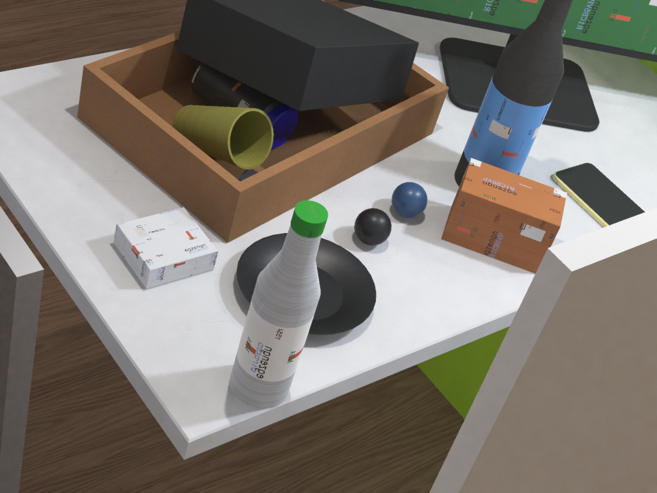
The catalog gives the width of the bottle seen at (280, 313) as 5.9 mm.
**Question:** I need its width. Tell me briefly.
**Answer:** It looks closer to 5.9 cm, so I'd double-check that 5.9 mm.

